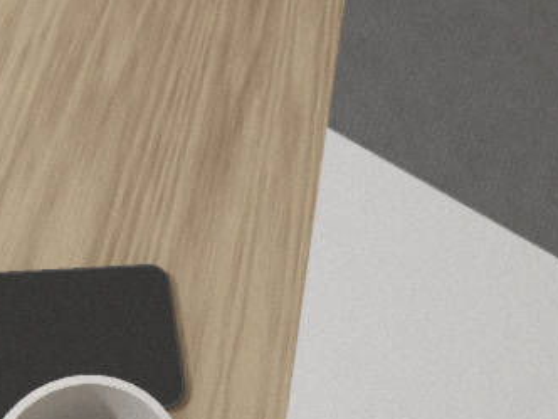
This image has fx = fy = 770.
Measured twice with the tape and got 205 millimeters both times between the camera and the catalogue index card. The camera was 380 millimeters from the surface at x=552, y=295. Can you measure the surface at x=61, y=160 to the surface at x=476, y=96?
1215 millimeters
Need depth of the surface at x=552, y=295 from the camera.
380 millimeters
